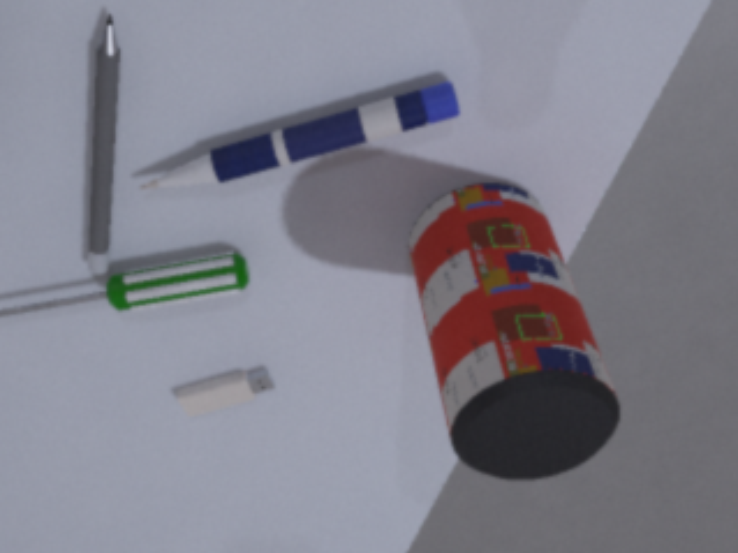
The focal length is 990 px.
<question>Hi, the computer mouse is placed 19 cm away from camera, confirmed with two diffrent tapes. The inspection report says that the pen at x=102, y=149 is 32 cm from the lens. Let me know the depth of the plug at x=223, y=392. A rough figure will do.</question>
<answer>41 cm</answer>
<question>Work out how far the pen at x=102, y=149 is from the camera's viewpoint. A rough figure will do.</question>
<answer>32 cm</answer>
